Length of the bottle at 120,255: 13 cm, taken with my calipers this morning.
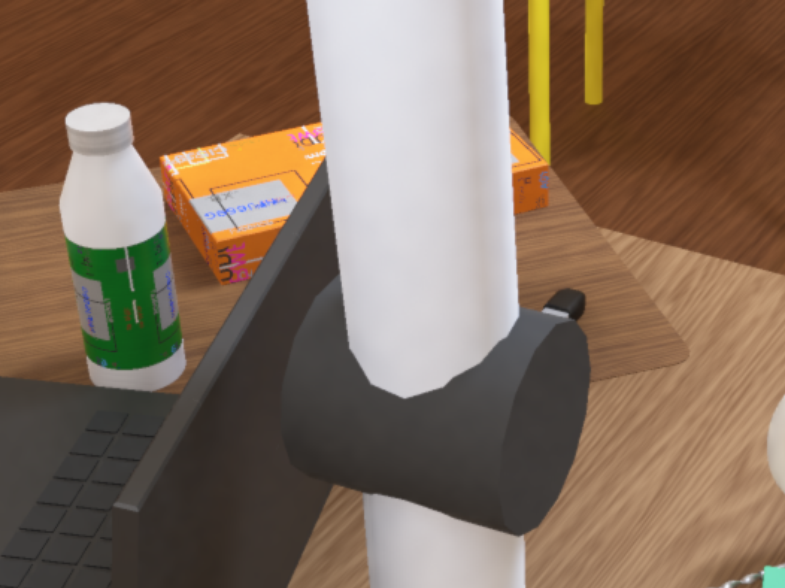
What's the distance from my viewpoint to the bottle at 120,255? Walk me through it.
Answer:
Physical size = 13.0 cm (given)
Endpoints: (96, 103), (139, 390)
Size in pixels = √((139 − 96)² + (390 − 103)²) = 290 px
Focal length ≈ 1790 px
Distance = focal length × physical size / size in pixels = 1790 × 13.0 / 290 = 80.2 cm
